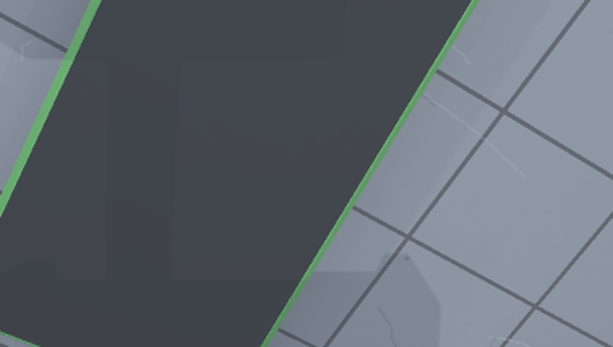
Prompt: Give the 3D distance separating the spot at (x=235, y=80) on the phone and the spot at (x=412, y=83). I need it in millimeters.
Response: 39

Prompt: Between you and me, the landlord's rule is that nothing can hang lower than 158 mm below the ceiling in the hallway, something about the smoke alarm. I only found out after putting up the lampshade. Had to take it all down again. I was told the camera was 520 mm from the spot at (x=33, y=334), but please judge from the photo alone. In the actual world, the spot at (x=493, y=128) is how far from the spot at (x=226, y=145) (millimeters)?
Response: 63

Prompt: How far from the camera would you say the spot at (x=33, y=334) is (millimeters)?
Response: 266

